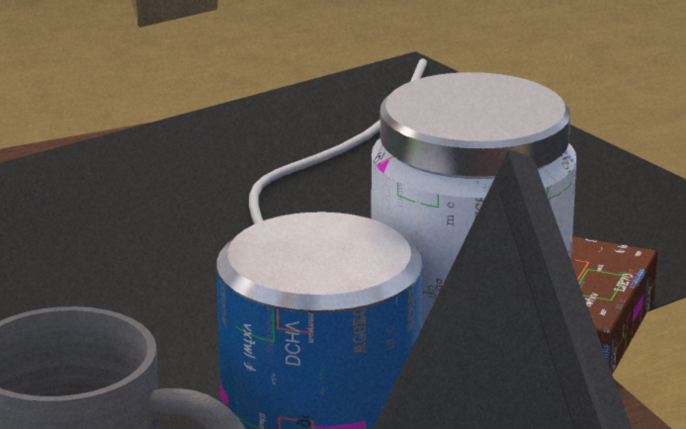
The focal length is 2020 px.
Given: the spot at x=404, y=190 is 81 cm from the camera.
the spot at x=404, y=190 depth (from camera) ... 81 cm
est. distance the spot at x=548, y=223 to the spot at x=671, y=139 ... 289 cm
